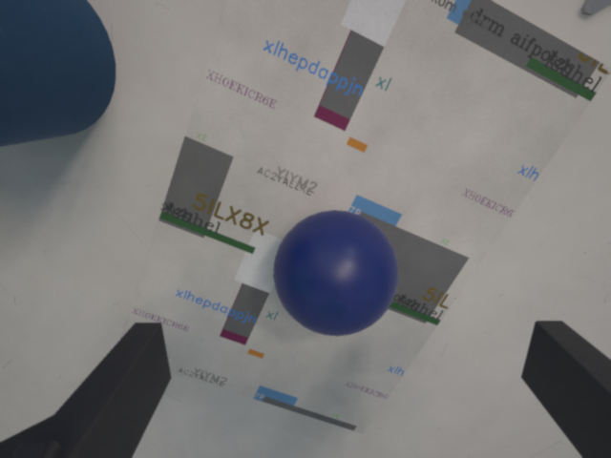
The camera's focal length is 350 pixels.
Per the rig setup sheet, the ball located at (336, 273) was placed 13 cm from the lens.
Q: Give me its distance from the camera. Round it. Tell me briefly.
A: The depth at the ball located at (336, 273) is 13 cm.
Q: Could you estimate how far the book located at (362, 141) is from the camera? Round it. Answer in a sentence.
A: The z-distance from the camera to the book located at (362, 141) is 16 cm.
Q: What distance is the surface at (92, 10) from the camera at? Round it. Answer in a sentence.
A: The camera is separated from the surface at (92, 10) by 16 cm.
